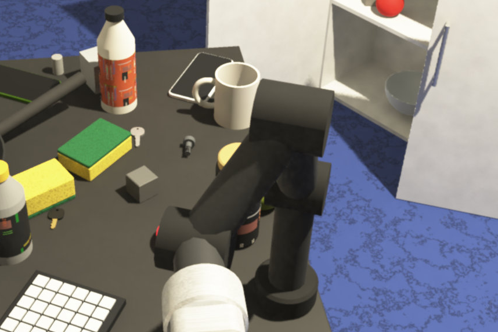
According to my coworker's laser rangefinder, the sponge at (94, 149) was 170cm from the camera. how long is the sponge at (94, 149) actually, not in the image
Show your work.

Depth ~ 170.0 cm (from the question)
Edges: (68, 170), (120, 127)
Apparent span = sqrt((120 - 68)**2 + (170 - 127)**2) = 67 px
Focal length ~ 840 px
Physical span = depth * apparent span / focal length = 170.0 * 67 / 840 = 13.6 cm
